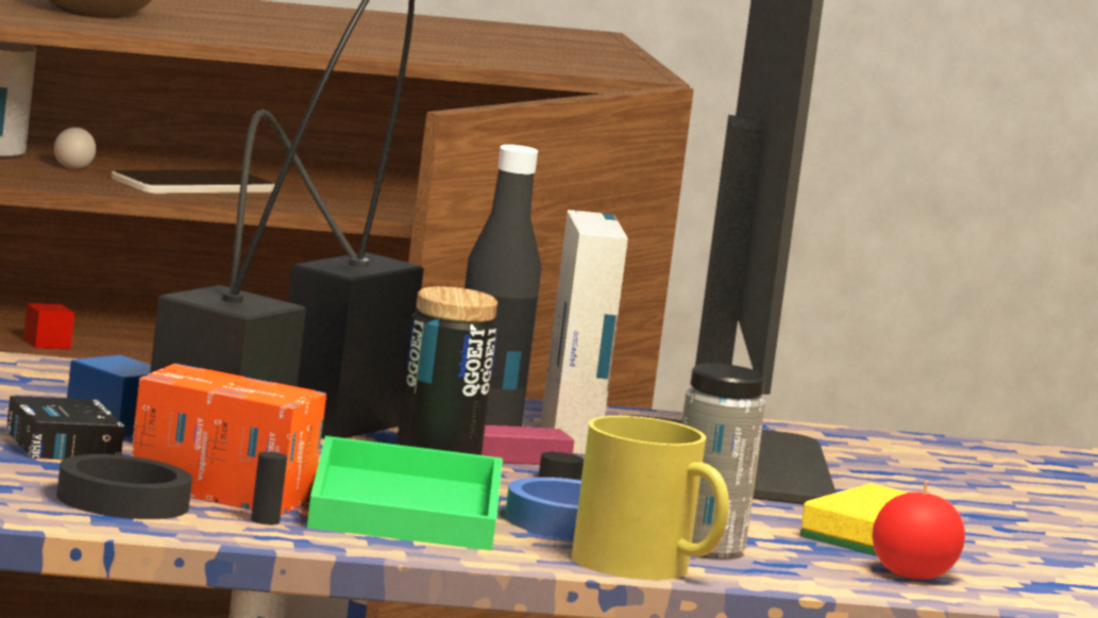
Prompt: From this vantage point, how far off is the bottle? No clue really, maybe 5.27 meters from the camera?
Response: approximately 4.64 meters

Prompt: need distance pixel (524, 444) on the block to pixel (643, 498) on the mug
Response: approximately 0.34 meters

